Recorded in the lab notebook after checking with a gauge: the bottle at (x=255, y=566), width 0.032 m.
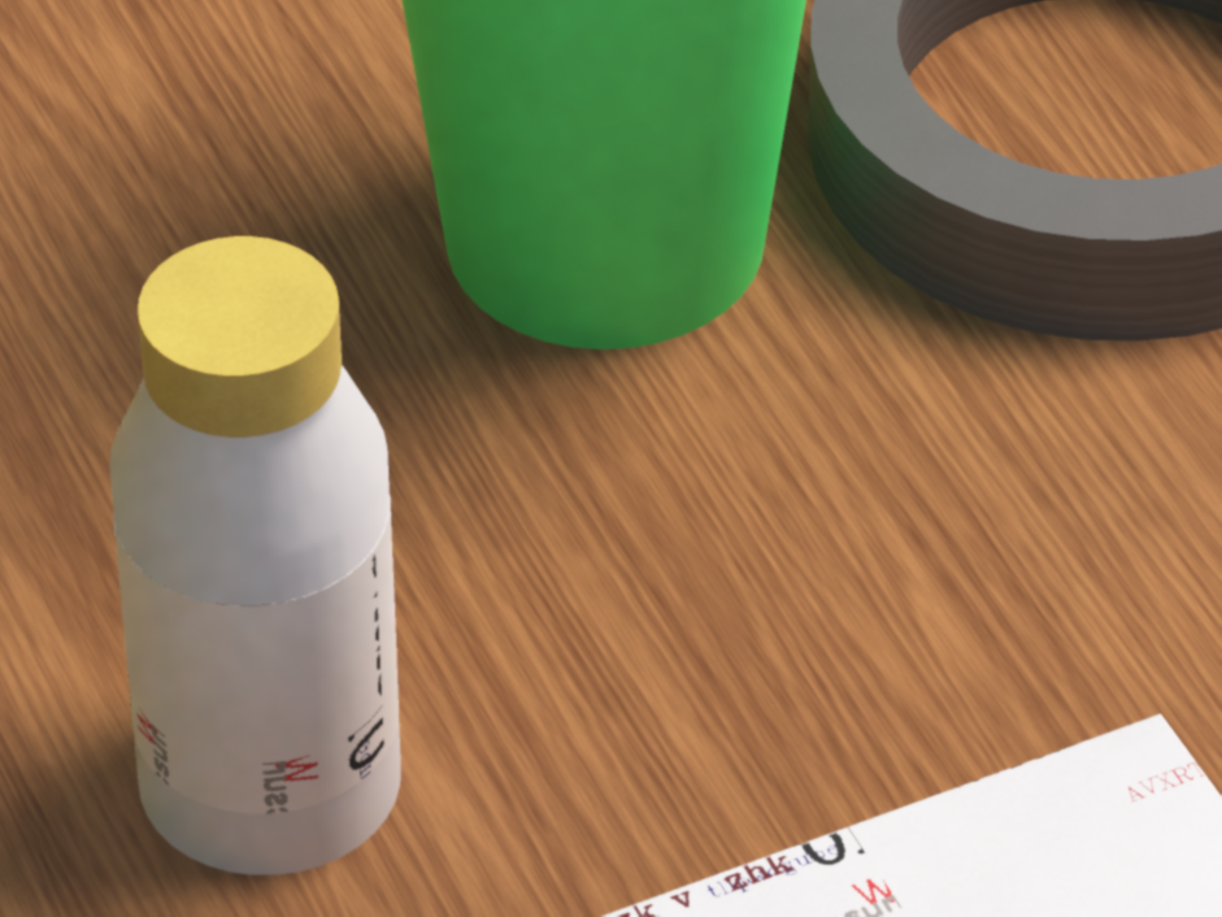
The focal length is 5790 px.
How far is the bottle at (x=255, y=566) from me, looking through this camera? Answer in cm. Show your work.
Physical size = 3.2 cm (your figure)
Opposite edges: (118, 566), (391, 545)
Size in pixels = √((391 - 118)² + (566 - 545)²) = 274 px
Depth = focal length × physical size / size in pixels = 5790 × 3.2 / 274 = 67.6 cm
